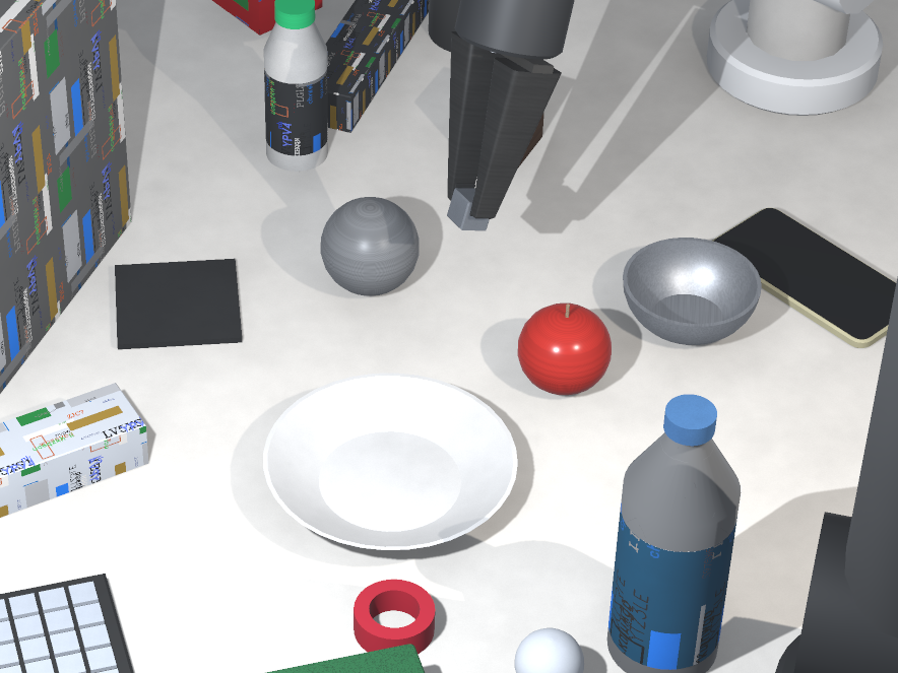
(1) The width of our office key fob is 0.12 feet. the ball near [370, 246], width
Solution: 0.2 feet
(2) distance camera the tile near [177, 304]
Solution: 6.1 feet
